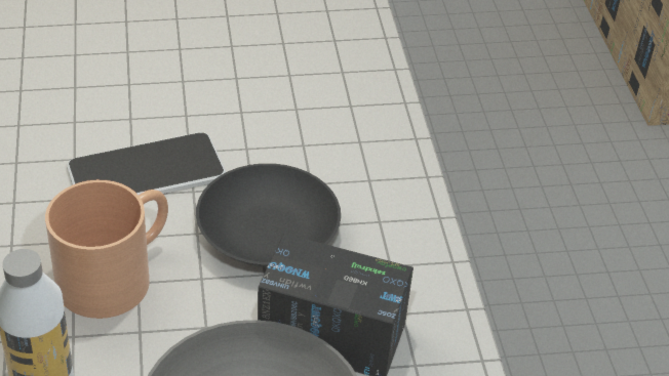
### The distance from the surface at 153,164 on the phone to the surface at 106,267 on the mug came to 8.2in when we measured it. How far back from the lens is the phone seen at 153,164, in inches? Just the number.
48.9

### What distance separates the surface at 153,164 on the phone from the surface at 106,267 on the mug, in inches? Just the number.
8.2

